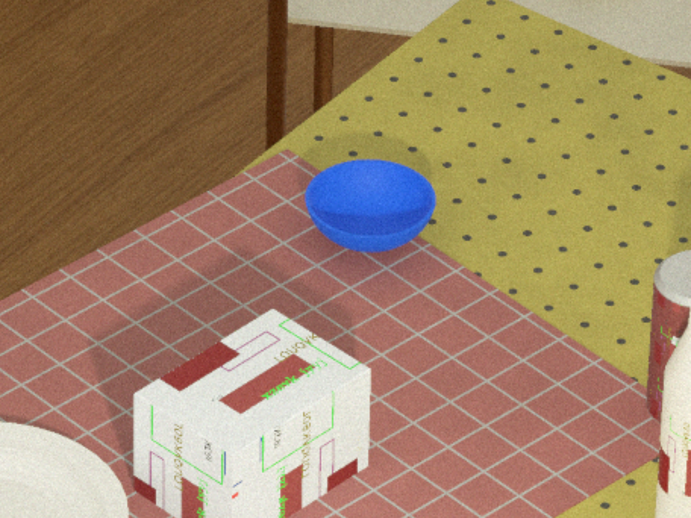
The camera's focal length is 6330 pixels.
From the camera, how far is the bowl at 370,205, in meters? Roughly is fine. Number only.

4.7

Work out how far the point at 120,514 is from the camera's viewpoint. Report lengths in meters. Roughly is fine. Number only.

4.4

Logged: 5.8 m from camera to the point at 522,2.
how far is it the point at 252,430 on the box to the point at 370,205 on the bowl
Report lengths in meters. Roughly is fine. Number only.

0.4

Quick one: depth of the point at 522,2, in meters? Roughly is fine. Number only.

5.8

